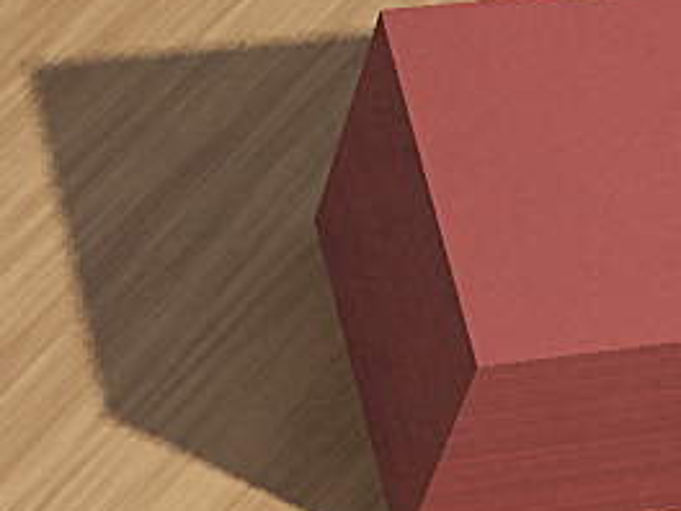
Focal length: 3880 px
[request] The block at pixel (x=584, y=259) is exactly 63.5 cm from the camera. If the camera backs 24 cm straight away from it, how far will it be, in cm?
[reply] 87.5
